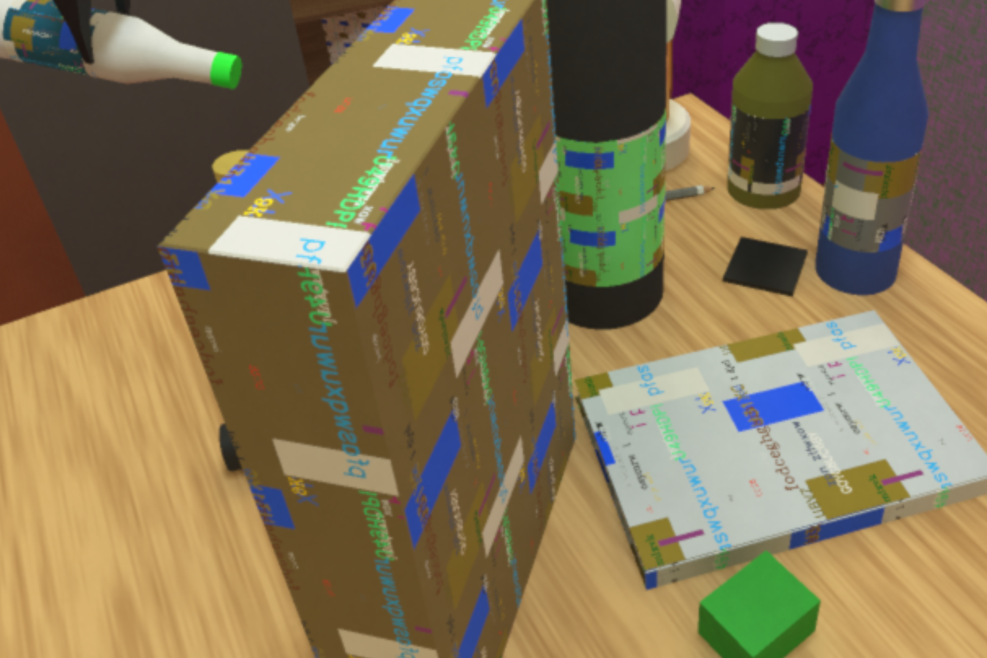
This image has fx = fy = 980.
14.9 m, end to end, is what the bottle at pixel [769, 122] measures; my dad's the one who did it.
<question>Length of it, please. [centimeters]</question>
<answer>I think there's been a mix-up: it looks like 14.9 centimeters, not 14.9 m.</answer>
